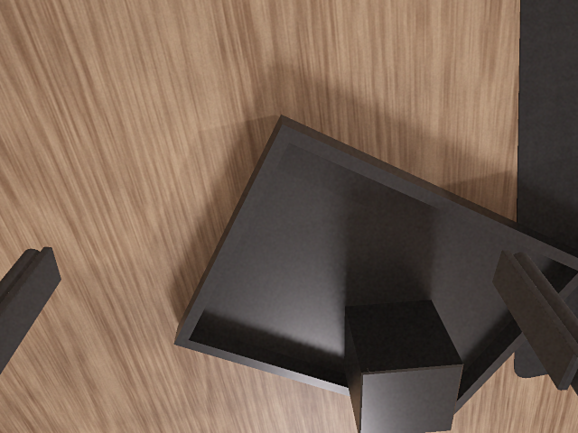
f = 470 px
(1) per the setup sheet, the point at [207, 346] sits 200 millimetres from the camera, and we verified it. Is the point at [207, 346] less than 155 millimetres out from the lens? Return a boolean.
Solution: False
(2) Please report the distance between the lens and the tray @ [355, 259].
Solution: Along the camera's viewing axis, the tray @ [355, 259] is 192 millimetres out.
